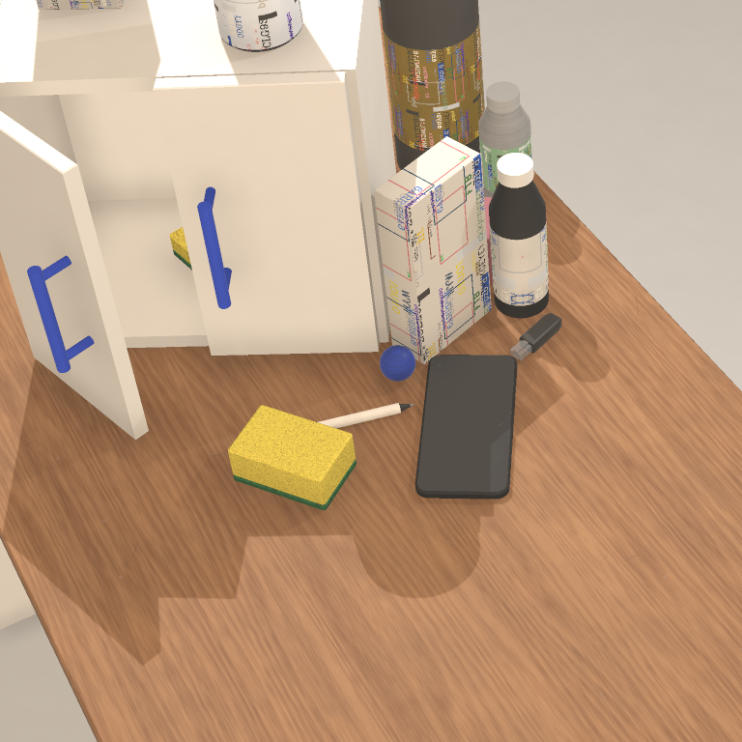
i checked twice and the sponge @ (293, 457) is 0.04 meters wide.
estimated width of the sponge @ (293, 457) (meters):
0.04
